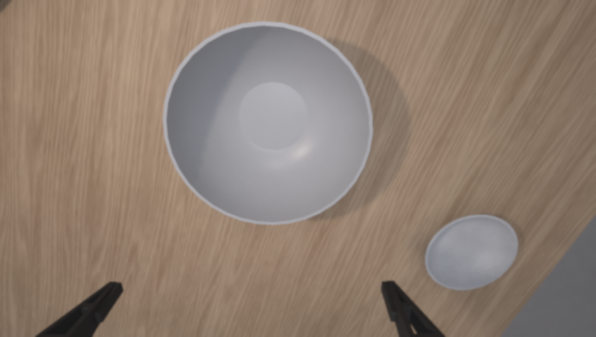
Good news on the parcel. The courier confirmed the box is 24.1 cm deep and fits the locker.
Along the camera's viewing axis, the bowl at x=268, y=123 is 34.6 cm out.
